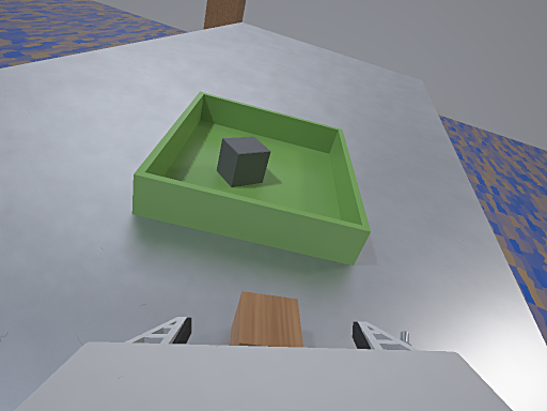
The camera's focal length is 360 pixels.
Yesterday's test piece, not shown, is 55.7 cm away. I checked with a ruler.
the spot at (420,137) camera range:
60.2 cm
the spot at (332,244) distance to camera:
27.1 cm
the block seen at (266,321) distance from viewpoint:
17.9 cm
